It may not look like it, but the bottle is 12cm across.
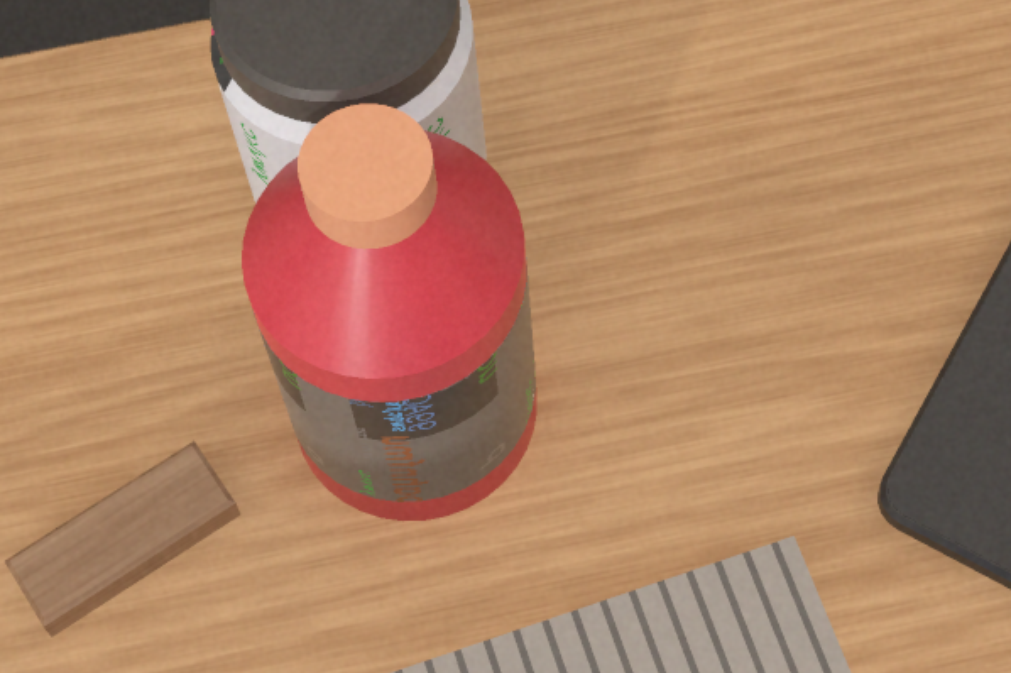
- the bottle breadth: 12cm
